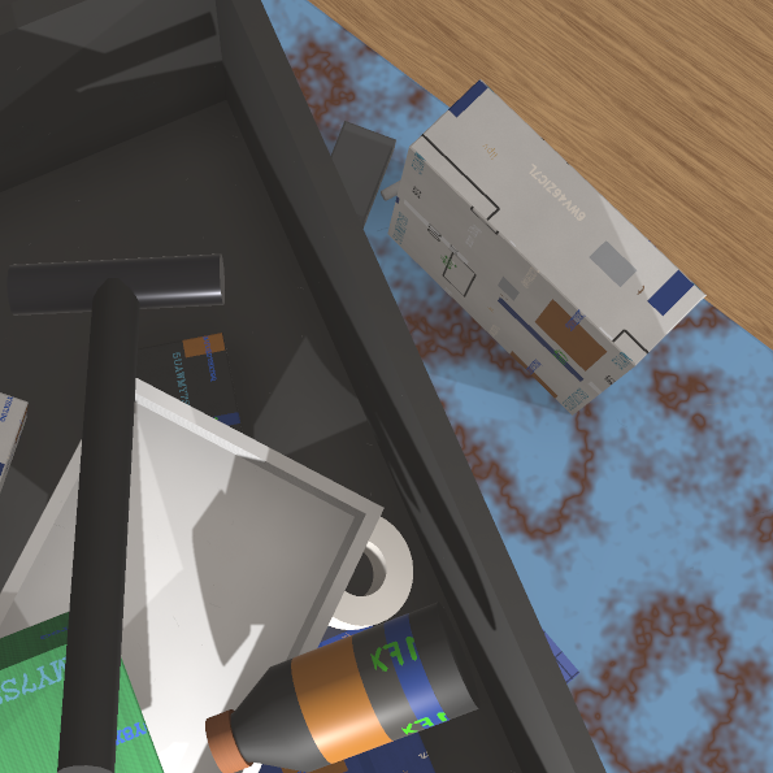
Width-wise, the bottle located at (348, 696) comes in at 5.4 cm.
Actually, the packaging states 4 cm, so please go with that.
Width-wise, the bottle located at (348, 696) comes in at 4 cm.
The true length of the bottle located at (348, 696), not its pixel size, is 9.9 cm.
